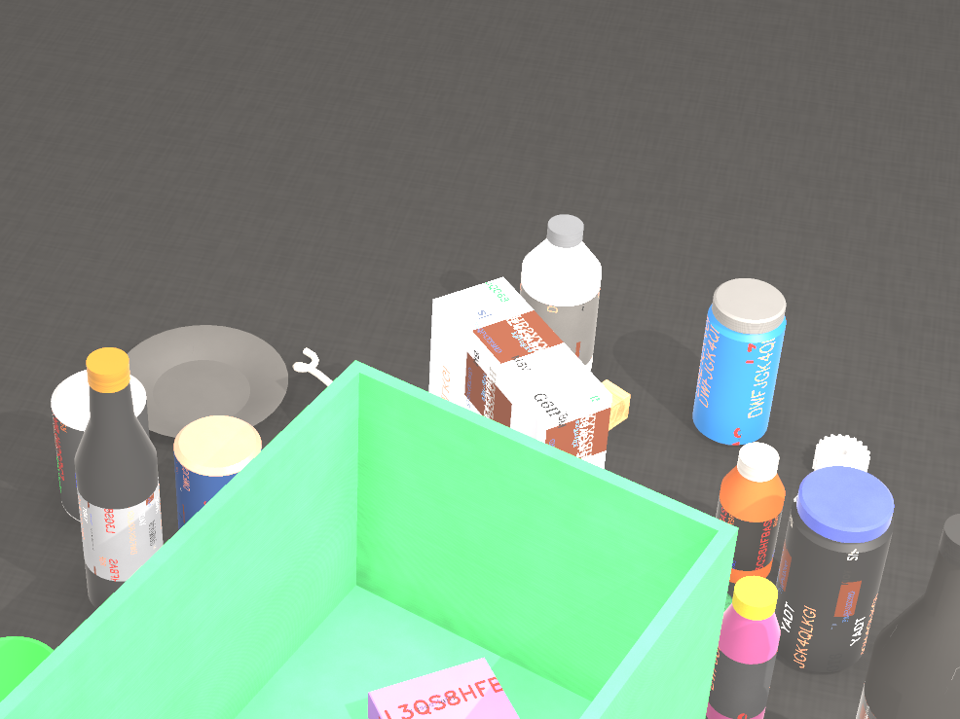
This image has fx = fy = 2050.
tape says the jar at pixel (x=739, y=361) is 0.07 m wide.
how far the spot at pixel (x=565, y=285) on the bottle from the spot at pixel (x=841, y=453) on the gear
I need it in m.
0.3 m
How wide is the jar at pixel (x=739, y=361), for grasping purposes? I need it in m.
0.07 m wide.
